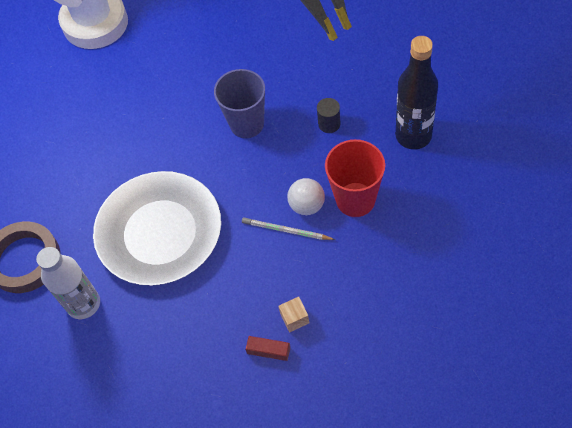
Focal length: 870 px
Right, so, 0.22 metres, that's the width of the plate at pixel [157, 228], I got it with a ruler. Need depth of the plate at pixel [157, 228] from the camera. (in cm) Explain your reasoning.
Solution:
True span ~ 22.0 cm (as stated)
Opposite edges: (93, 228), (220, 228)
Span in pixels = 220 - 93 = 127 px
Distance = focal length * true span / span in pixels = 870 * 22.0 / 127 = 150.7 cm
